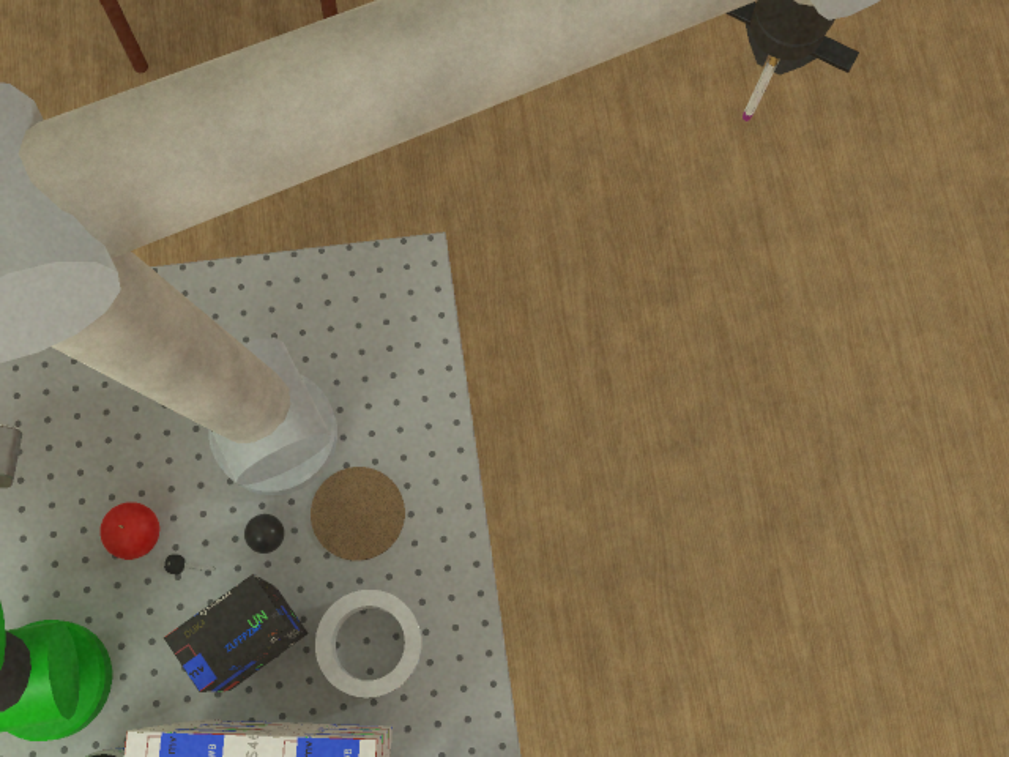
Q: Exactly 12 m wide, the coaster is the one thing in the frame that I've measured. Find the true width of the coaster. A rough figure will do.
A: 12 m can't be right. It looks like about 0.1 m.
